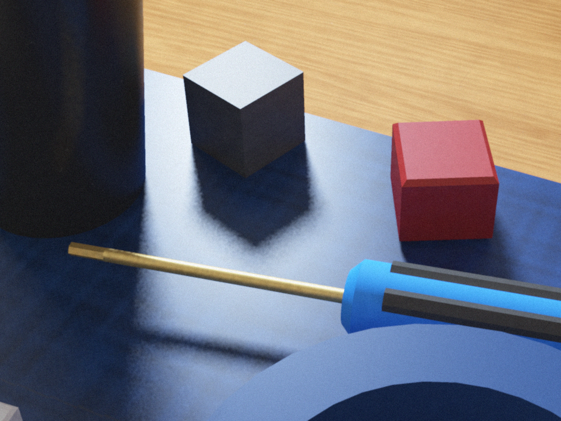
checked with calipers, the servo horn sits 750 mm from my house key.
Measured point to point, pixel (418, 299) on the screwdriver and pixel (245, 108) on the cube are 83 mm apart.
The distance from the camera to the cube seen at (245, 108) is 290 mm.
